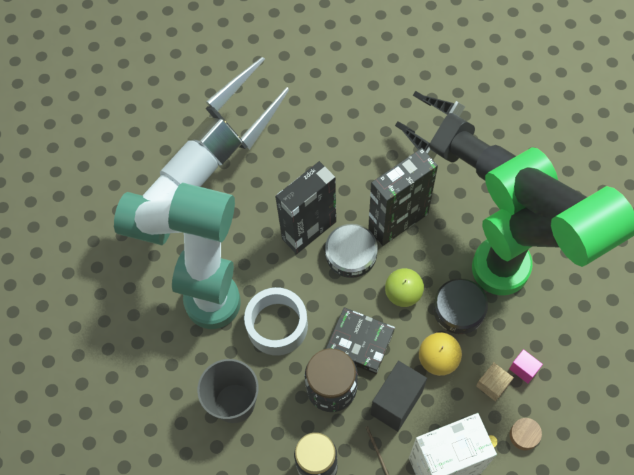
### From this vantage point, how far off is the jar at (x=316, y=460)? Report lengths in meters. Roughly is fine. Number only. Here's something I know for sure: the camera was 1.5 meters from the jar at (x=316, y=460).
1.5

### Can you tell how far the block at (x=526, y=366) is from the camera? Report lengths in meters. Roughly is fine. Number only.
1.7

